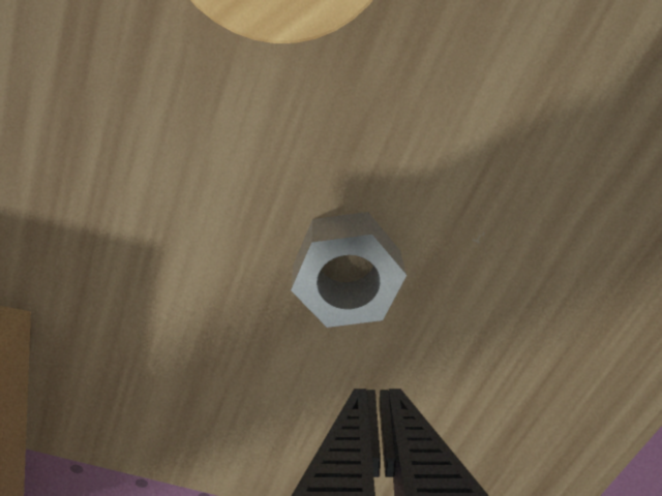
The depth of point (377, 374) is 22 cm.
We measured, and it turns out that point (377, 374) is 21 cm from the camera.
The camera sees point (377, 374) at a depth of 21 cm.
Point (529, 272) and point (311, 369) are 8 cm apart.
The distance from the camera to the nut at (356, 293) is 18 cm.
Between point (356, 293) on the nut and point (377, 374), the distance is 4 cm.
